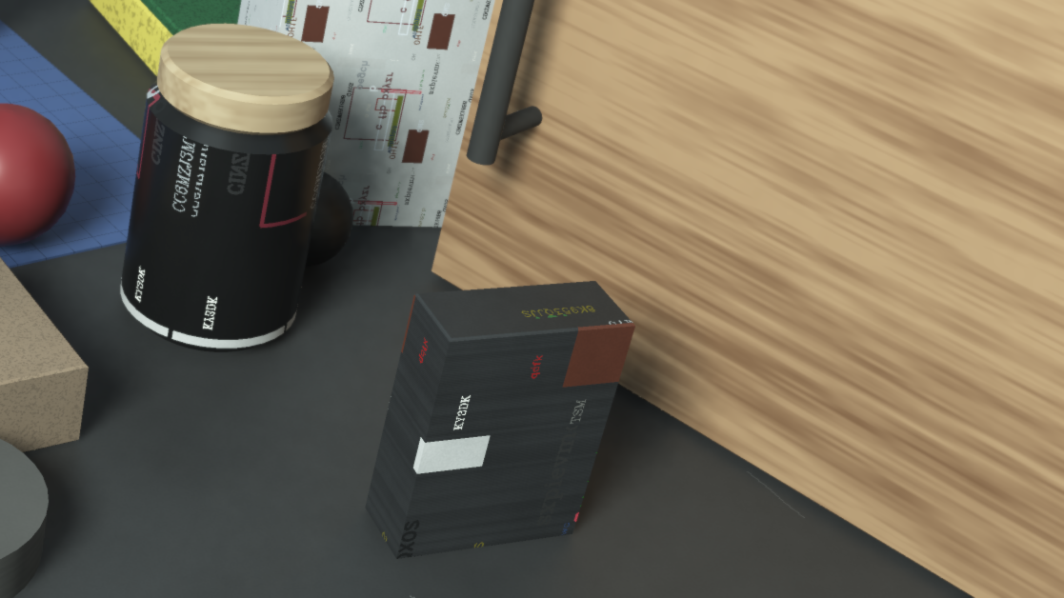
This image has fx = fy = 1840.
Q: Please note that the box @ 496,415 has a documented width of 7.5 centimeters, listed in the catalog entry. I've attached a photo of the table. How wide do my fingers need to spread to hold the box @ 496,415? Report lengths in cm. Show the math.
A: Real size = 7.5 cm (from the question)
Answer: 7.5 cm
